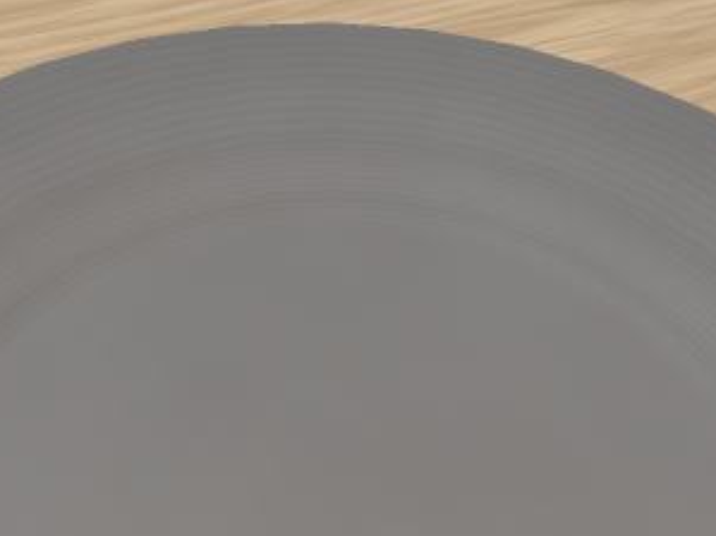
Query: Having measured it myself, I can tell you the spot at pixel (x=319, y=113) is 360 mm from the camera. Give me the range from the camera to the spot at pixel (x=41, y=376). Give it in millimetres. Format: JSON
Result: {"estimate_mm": 298}
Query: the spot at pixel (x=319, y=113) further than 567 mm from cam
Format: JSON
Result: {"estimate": false}
